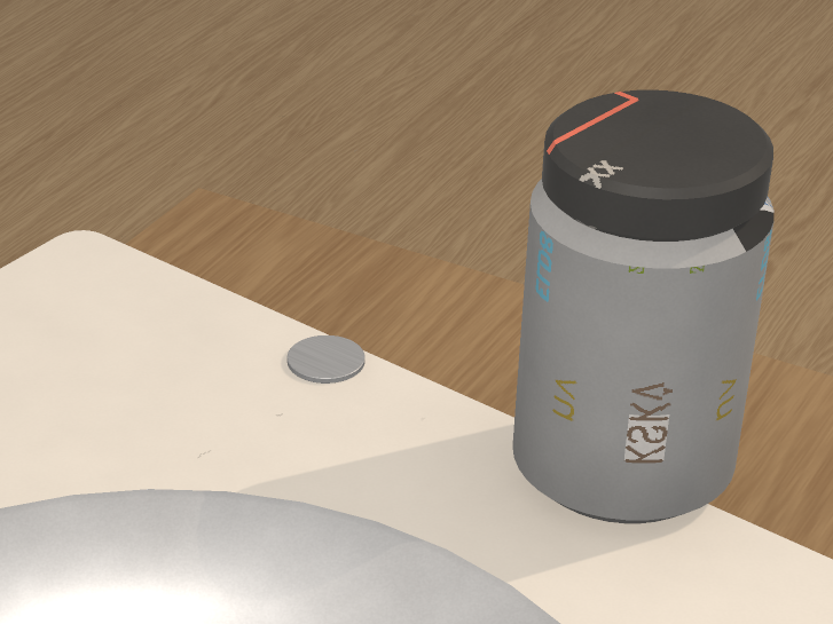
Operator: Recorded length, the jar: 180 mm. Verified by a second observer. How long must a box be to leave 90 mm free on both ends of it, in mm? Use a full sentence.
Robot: That would be 360 mm.
